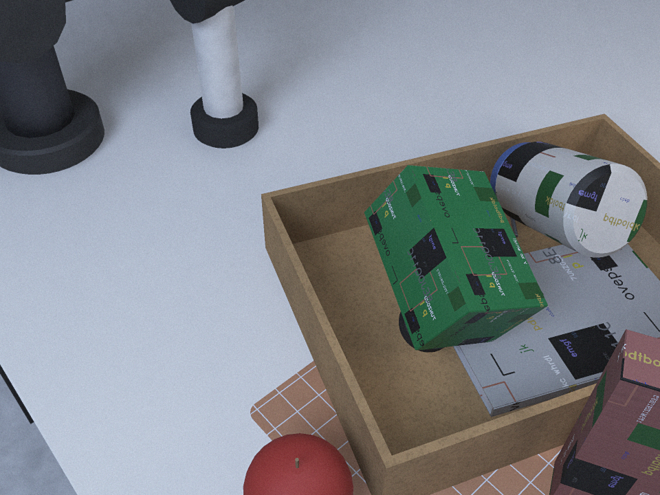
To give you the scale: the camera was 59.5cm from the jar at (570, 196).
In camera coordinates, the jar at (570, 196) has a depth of 59.5cm.
